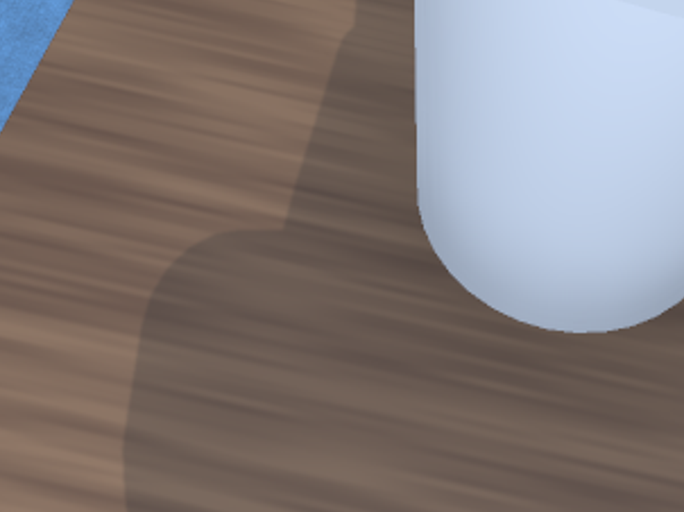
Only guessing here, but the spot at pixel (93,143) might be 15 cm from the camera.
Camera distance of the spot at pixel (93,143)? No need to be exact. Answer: I'd say 19 cm.
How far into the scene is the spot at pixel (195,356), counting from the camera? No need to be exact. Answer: 16 cm or so.
